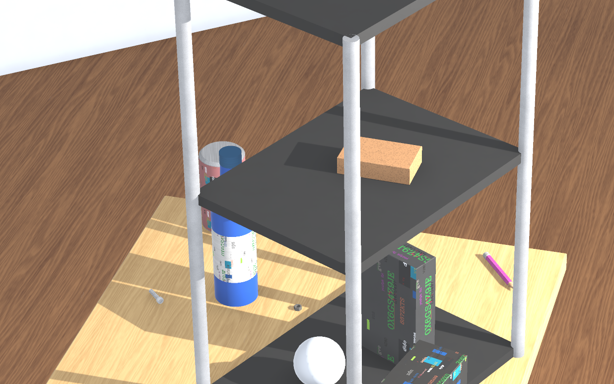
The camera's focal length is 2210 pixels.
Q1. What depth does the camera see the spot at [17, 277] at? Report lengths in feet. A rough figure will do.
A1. 15

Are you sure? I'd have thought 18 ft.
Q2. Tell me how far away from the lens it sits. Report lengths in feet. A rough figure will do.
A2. 15

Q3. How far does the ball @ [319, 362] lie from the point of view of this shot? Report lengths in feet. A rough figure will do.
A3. 9

